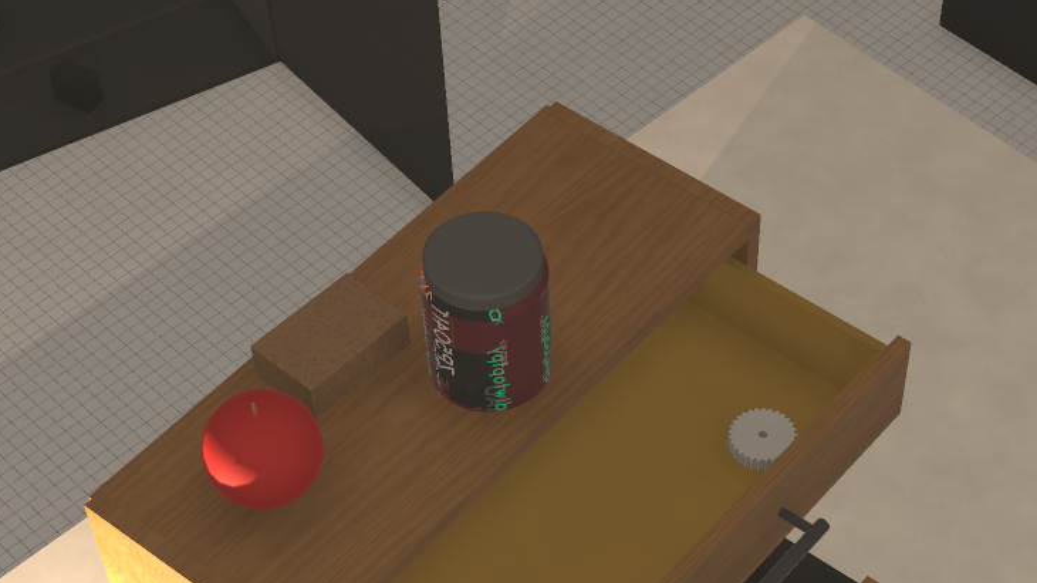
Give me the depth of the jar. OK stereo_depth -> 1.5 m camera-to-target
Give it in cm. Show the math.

Distance = 150.0 cm (your figure)
So the depth is 150.0 cm.
